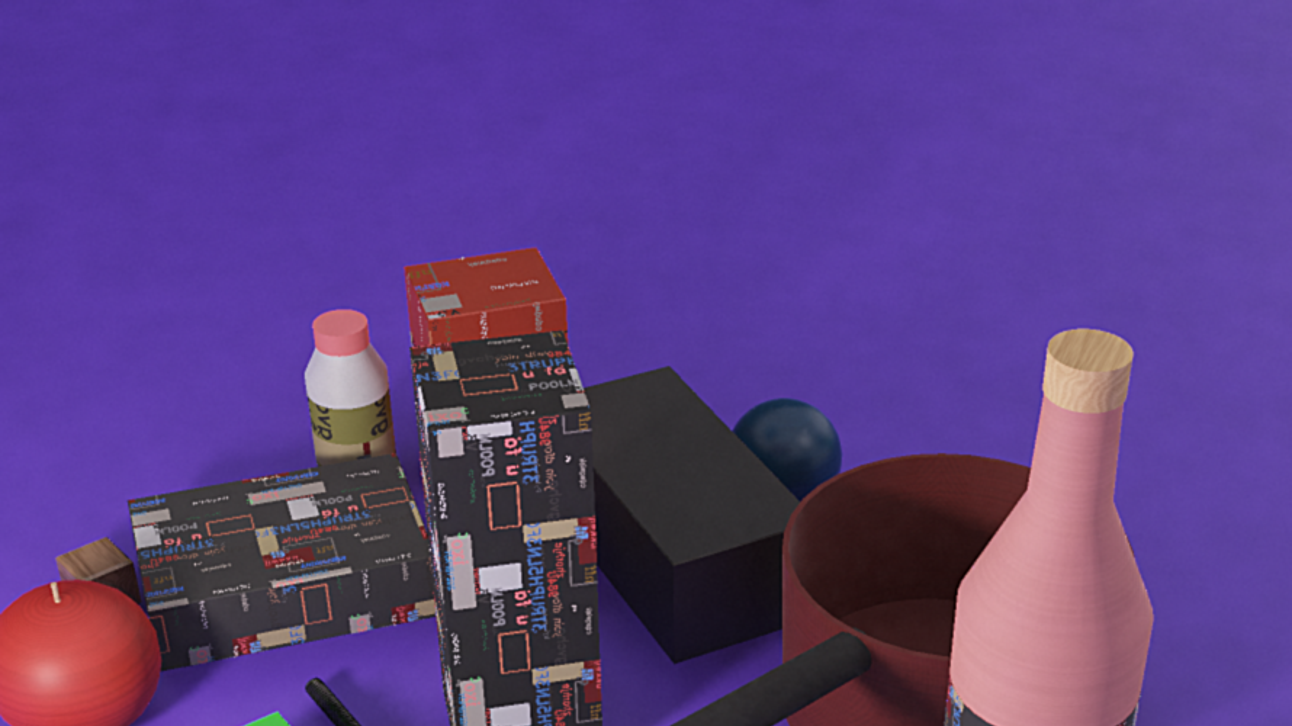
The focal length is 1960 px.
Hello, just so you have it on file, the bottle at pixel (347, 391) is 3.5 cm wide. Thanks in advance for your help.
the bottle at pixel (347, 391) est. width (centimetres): 3.5
